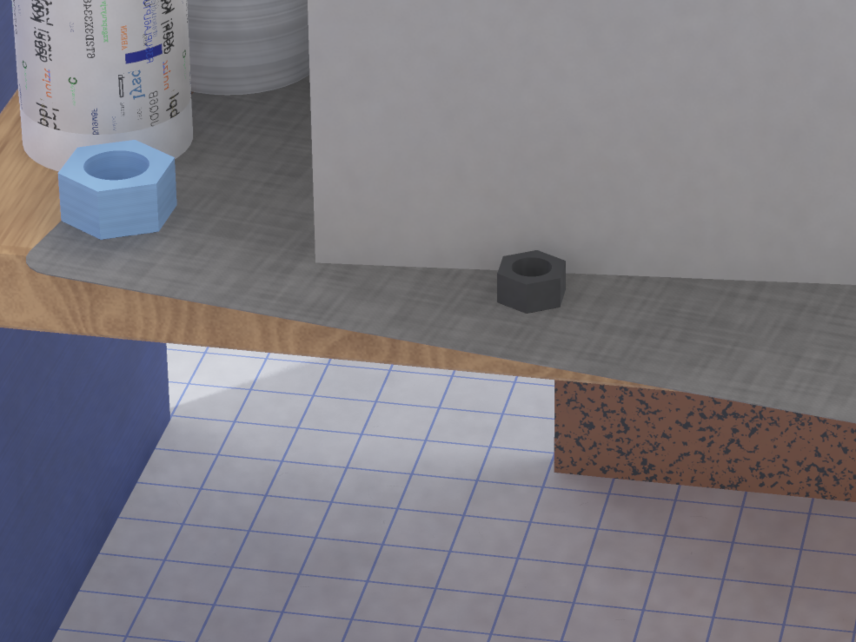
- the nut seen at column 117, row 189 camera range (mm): 1159
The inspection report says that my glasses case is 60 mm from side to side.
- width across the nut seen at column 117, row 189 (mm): 36
